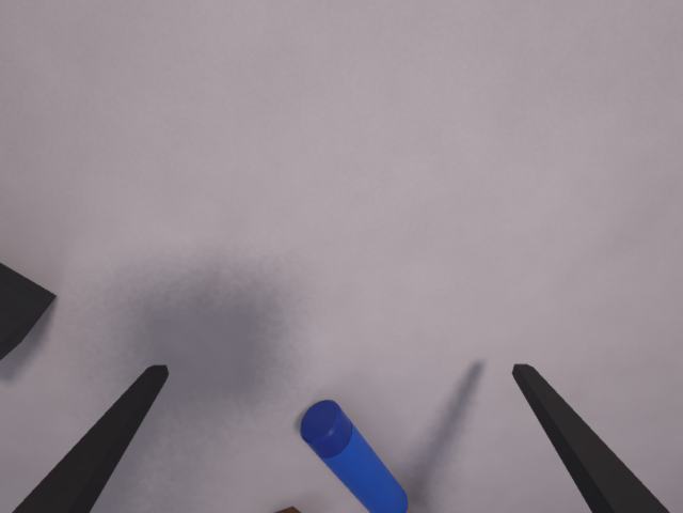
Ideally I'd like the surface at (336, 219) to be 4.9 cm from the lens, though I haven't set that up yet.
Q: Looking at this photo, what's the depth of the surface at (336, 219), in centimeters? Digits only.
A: 9.5
